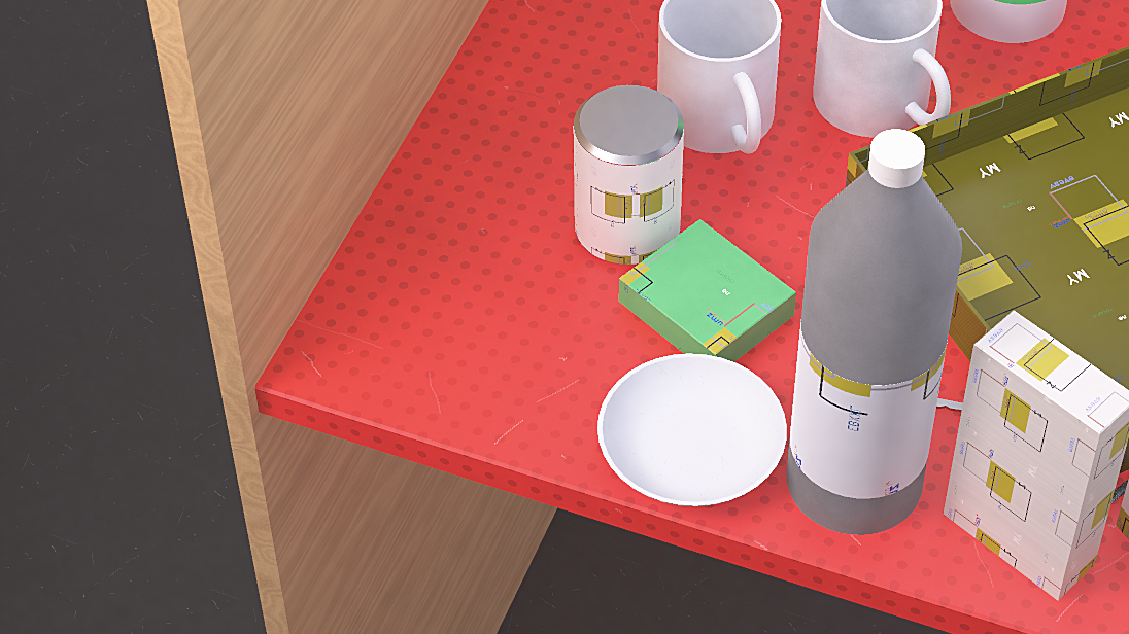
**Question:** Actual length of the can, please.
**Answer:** 0.13 m.

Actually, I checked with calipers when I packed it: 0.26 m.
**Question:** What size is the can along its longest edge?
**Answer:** 0.26 m.

